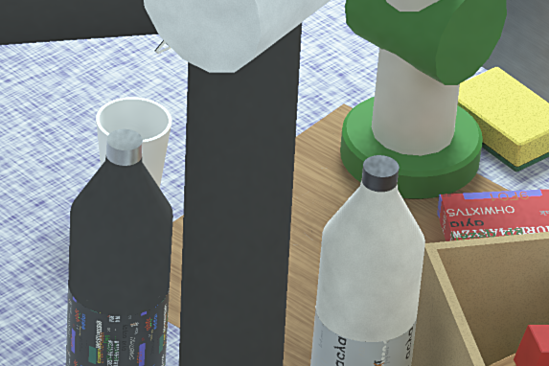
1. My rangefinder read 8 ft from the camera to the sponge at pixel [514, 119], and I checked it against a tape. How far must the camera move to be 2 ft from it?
6 ft
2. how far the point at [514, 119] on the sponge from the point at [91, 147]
1 ft
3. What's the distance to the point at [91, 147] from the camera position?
8 ft
